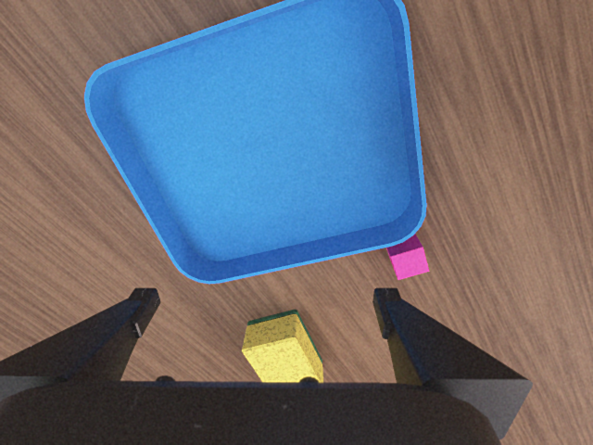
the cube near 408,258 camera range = 10.4 inches
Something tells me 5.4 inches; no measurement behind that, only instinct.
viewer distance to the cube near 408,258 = 10.4 inches
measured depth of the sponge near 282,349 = 12.1 inches
